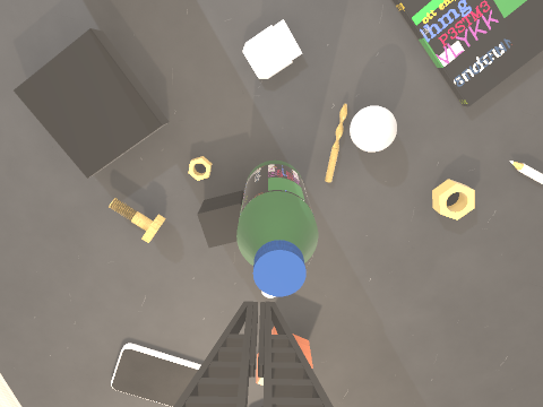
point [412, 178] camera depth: 364 mm
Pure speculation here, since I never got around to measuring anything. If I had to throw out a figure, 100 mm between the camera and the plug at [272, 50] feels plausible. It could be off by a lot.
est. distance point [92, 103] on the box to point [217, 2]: 135 mm
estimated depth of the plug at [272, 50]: 315 mm
